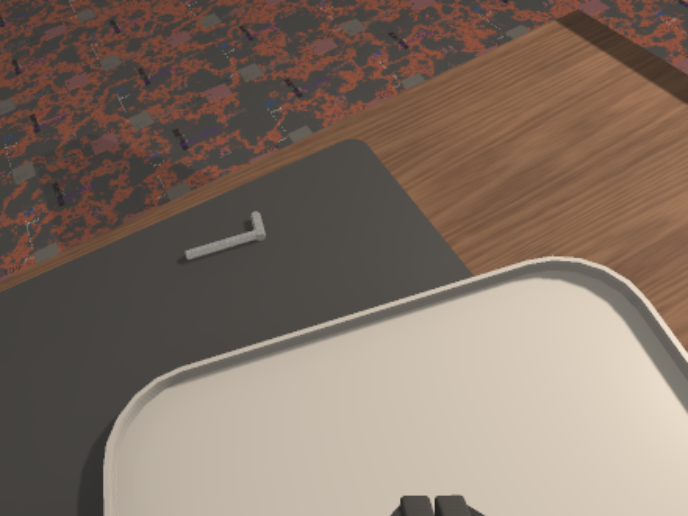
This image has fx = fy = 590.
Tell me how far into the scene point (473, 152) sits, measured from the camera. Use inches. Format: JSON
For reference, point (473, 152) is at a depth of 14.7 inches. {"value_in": 14.7}
